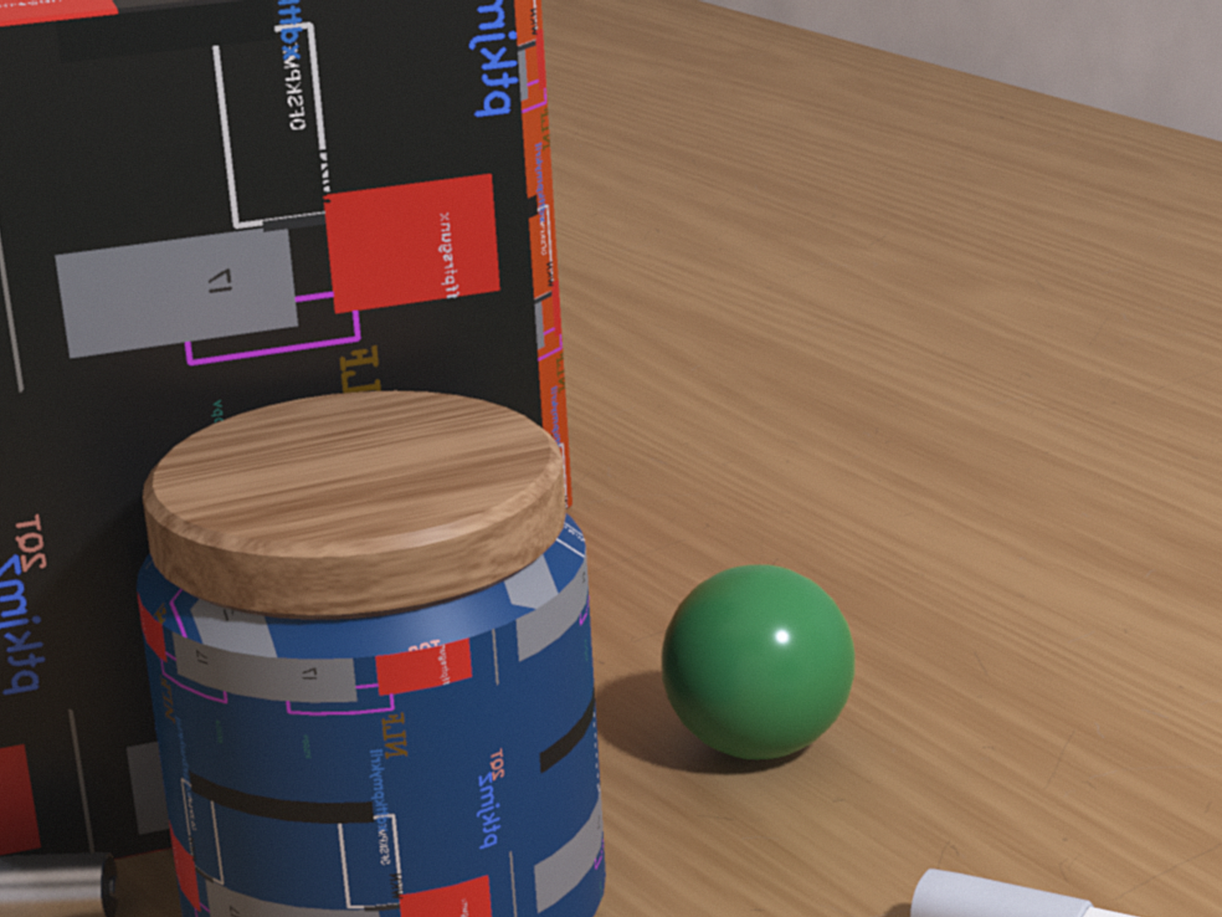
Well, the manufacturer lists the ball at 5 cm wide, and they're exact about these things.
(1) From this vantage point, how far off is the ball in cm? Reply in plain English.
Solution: Measured from the camera, the ball is 66.3 cm away.
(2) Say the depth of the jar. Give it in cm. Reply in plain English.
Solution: Seen from the camera, the jar lies at a depth of 55 cm.
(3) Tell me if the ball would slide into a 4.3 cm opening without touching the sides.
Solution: no
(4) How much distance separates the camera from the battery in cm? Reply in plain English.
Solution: The camera depth at the battery is 62.1 cm.
